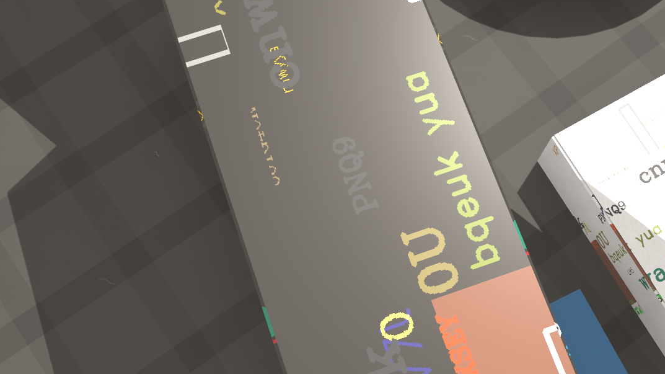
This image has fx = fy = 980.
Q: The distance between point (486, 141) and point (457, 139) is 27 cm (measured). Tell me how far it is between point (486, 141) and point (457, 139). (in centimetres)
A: 27 cm
